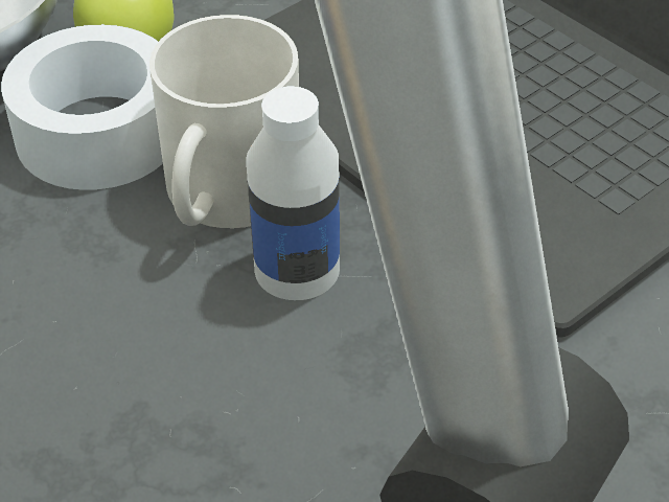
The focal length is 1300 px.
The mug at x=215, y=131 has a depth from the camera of 75 cm.
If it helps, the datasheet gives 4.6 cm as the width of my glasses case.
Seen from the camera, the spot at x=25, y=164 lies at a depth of 84 cm.
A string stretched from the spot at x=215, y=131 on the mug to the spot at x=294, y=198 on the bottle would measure 8 cm.
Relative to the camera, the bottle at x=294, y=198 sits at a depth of 70 cm.
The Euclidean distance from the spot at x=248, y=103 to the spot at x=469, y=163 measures 33 cm.
